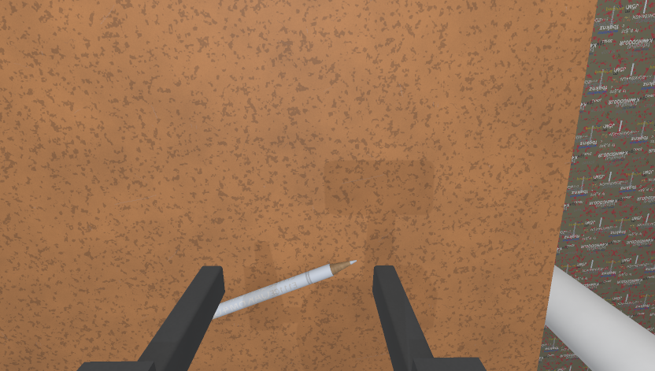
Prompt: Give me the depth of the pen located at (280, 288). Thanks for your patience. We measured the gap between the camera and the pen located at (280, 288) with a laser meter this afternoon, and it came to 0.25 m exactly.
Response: 0.25 m

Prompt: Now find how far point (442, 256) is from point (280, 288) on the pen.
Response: about 0.145 m

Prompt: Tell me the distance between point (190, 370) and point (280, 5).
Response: about 0.332 m

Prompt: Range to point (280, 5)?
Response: about 0.197 m

